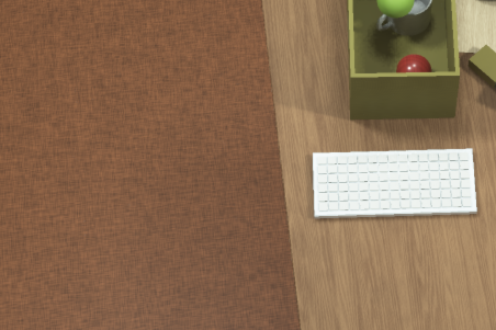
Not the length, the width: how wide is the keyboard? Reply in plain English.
Just about 0.4 ft.
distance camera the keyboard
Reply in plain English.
Its depth is about 11.5 ft.
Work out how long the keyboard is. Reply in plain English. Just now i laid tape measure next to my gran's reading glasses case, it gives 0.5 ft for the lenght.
Maybe 1 ft.
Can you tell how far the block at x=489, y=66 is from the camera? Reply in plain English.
I'd say 11.9 ft.
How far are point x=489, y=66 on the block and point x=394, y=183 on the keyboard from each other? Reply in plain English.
1 ft
